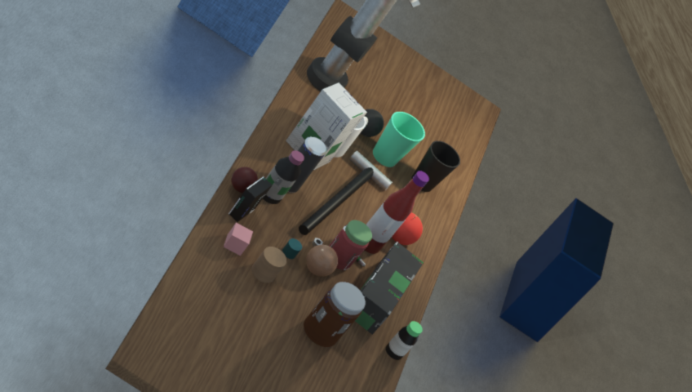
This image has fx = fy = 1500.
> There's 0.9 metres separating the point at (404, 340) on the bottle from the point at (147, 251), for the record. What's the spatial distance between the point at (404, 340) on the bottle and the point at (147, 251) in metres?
0.9 metres
